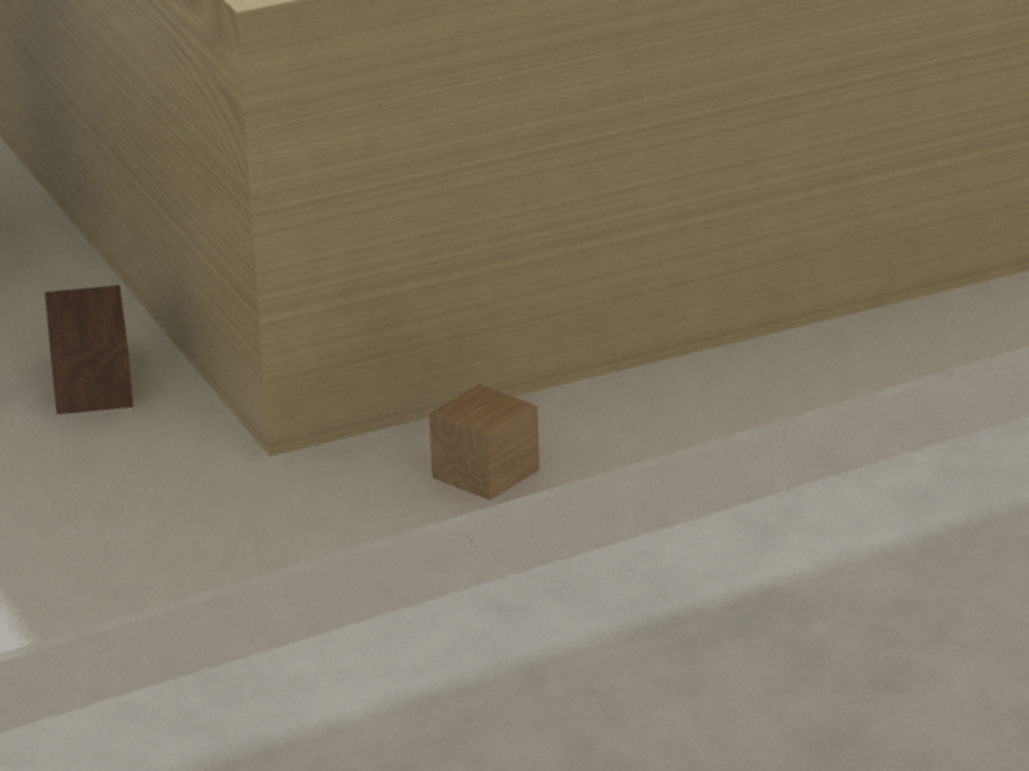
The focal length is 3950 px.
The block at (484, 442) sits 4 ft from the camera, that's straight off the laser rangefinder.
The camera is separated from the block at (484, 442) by 4 ft.
